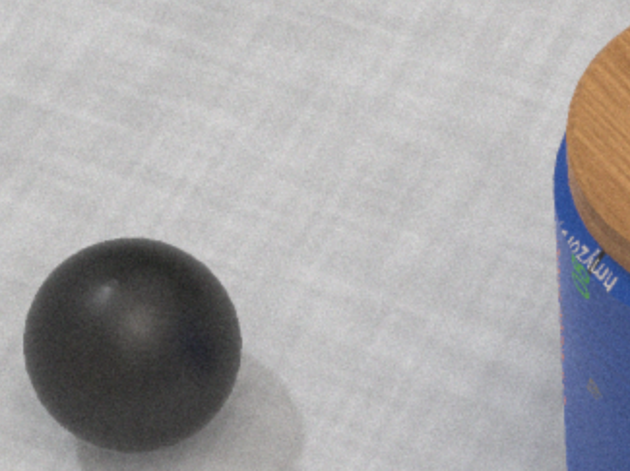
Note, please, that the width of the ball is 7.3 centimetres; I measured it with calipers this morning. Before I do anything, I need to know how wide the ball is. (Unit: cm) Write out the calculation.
Physical span = 7.3 cm (as stated)
There's nothing to calculate: the width is 7.3 cm.
